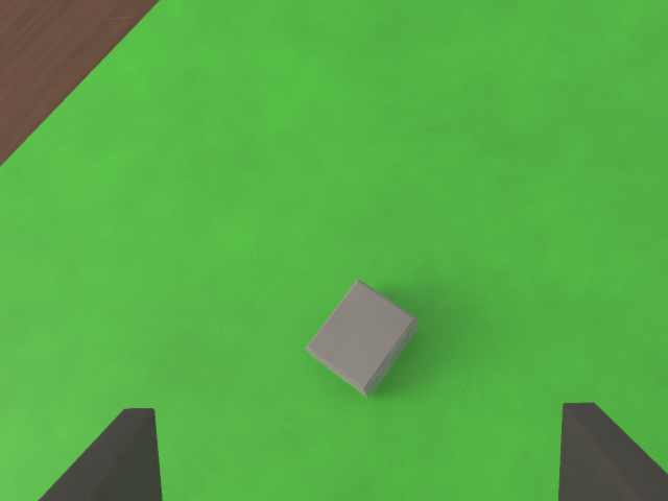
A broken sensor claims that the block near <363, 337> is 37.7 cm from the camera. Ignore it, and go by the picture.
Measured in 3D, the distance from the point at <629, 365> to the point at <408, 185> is 9.6 cm.
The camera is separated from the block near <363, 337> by 18.9 cm.
